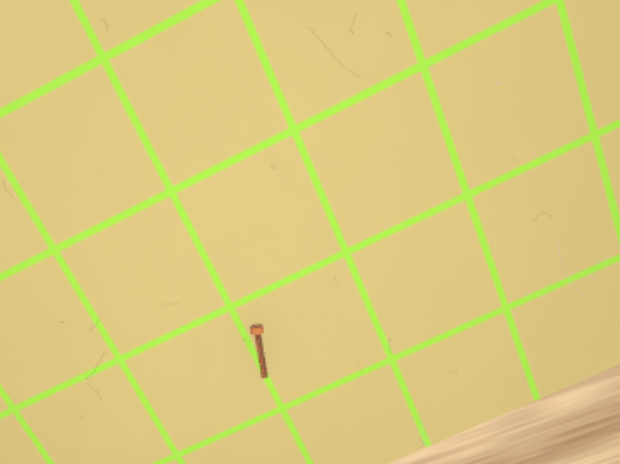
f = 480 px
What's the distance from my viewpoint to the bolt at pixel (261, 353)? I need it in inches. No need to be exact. 8
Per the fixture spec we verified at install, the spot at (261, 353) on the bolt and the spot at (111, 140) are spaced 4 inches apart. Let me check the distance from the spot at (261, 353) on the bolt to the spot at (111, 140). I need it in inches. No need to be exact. 4
